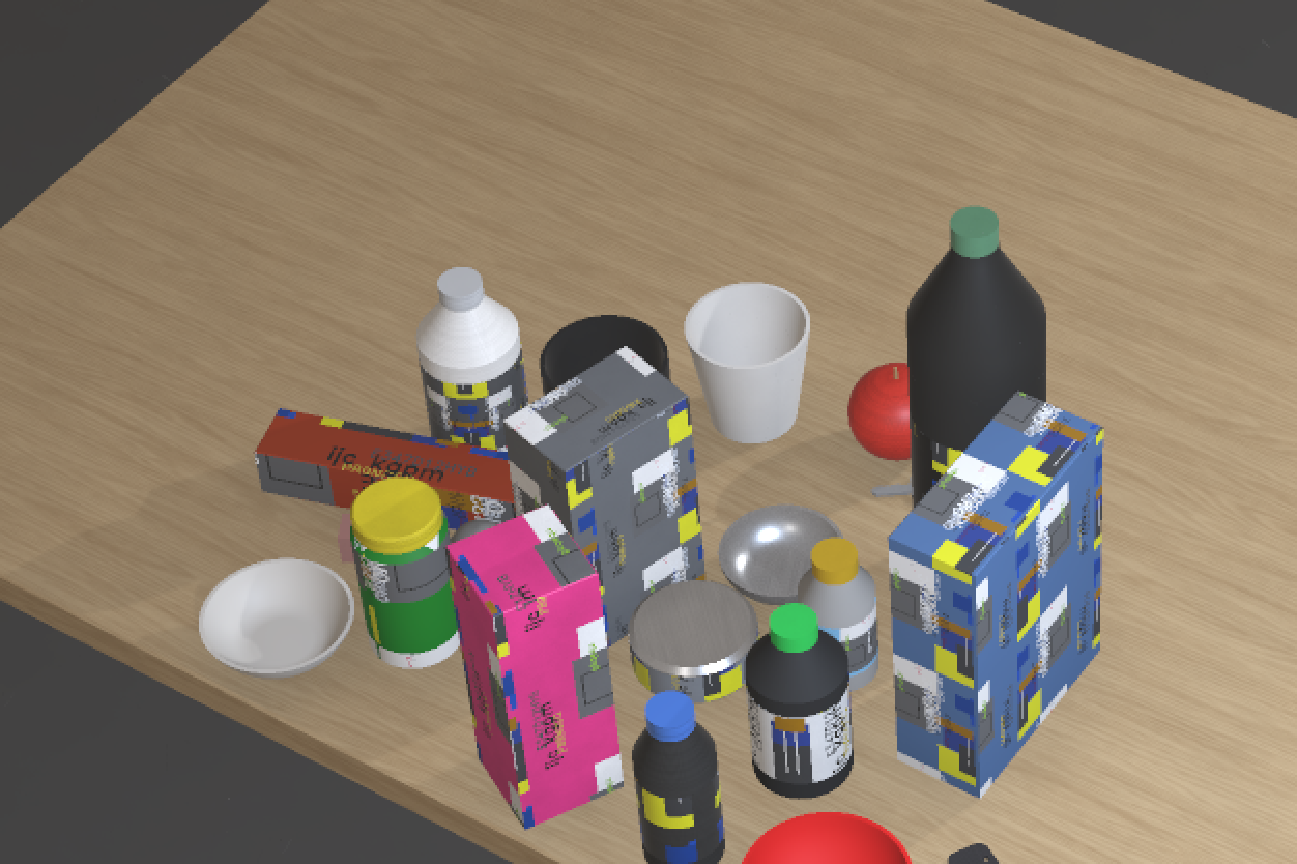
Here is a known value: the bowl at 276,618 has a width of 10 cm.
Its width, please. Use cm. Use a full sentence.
In reality, the bowl at 276,618 is 10 cm wide.
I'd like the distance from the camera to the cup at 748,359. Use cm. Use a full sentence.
In camera coordinates, the cup at 748,359 has a depth of 274 cm.
